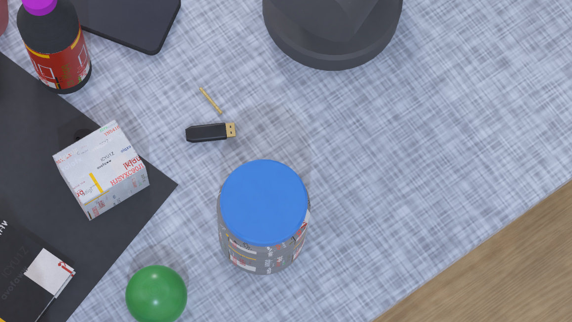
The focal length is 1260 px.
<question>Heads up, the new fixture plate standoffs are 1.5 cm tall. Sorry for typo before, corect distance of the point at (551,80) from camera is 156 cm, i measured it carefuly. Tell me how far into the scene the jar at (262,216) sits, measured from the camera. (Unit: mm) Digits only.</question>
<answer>1346</answer>
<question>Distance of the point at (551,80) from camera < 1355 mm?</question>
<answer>no</answer>
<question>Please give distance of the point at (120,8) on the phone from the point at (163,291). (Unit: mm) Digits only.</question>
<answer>379</answer>
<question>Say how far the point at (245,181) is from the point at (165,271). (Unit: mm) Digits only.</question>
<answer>146</answer>
